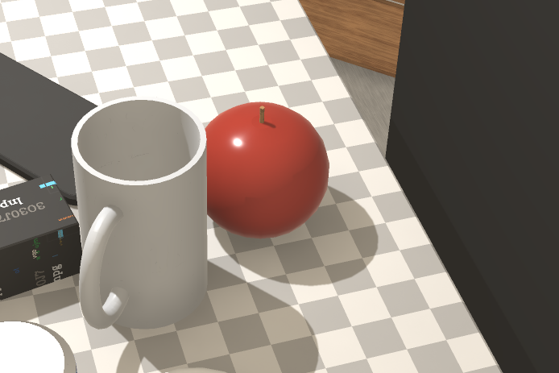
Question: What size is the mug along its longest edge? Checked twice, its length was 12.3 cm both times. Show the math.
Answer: Real size = 12.3 cm (from the question)
There's nothing to calculate: the length is 12.3 cm.
